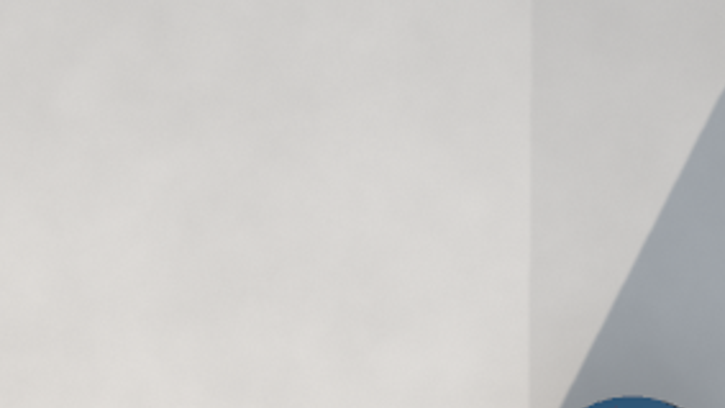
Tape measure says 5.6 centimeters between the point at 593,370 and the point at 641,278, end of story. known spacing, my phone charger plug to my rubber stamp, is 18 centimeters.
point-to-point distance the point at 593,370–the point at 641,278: 5.6 centimeters
